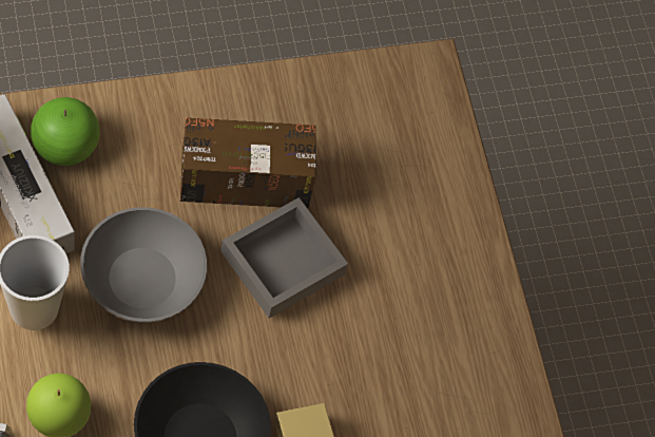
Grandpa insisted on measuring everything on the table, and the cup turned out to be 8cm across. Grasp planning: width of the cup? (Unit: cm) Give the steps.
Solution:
True span = 8.0 cm (your figure)
Answer: 8.0 cm
